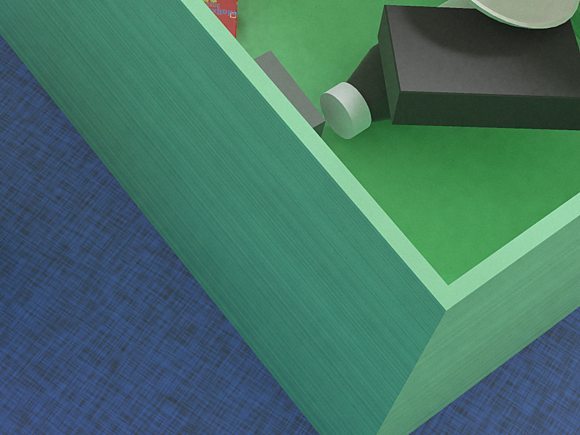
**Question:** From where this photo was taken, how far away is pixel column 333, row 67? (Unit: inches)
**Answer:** 34.4in.

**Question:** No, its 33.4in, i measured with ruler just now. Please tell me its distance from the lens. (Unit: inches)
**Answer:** 33.4in.

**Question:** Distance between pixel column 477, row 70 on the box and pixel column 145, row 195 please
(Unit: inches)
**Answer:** 7.4in.

